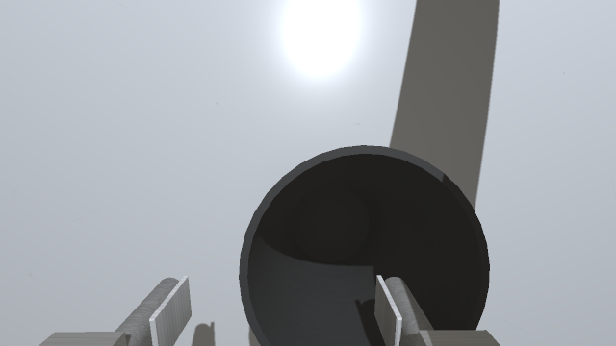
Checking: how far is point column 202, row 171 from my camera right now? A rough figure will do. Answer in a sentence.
Along the camera's viewing axis, point column 202, row 171 is 19 centimetres out.
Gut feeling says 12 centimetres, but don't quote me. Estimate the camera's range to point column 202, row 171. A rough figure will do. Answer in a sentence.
Relative to the camera, point column 202, row 171 sits at a depth of 19 centimetres.
